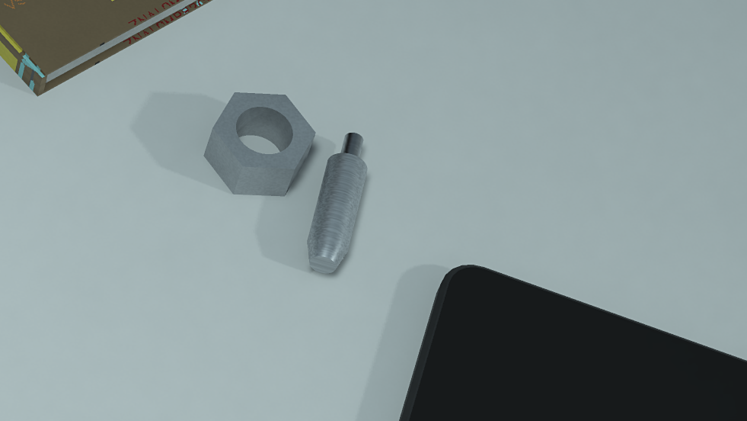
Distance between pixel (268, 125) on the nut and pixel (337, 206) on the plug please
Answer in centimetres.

3.5cm

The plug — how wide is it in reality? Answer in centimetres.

1.1cm

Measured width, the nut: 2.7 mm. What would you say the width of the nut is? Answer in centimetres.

About 2.7cm, going by the photo. Is 2.7 mm a typo?

